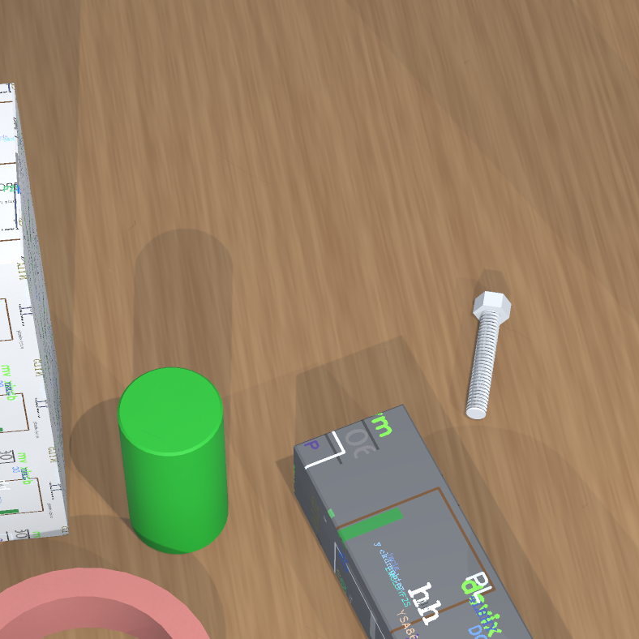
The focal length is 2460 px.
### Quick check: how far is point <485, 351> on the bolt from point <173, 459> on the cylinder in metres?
0.154 m.

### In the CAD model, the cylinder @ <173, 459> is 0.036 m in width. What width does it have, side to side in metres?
0.036 m.

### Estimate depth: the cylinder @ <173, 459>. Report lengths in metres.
0.863 m.

